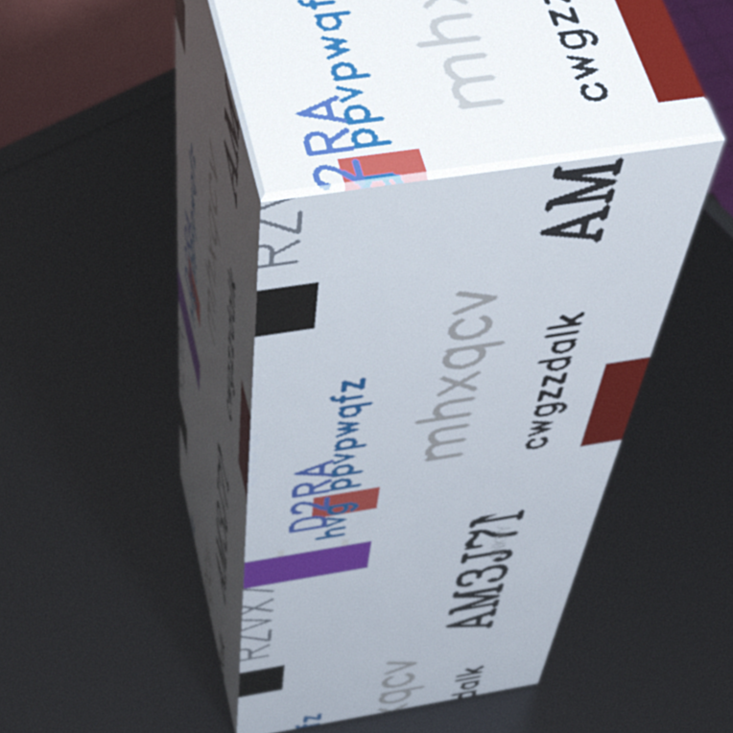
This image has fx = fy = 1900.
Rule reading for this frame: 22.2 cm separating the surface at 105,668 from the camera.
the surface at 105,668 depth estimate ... 22.2 cm
